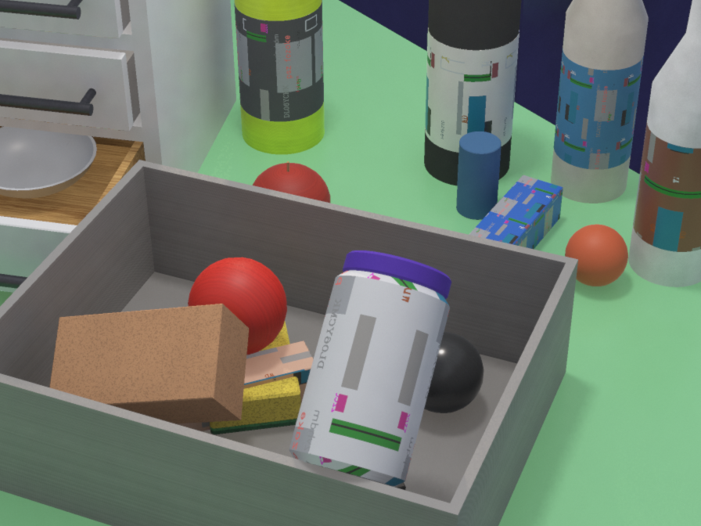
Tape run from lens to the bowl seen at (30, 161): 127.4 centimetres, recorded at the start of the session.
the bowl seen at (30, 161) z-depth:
127.4 centimetres.
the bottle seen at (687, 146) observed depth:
108.3 centimetres.
